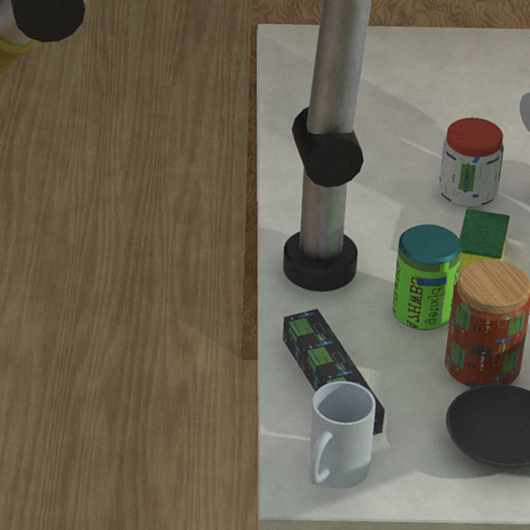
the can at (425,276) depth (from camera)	2.1 m
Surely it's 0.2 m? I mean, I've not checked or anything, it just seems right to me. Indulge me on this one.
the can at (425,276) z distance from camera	2.1 m
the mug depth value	1.9 m
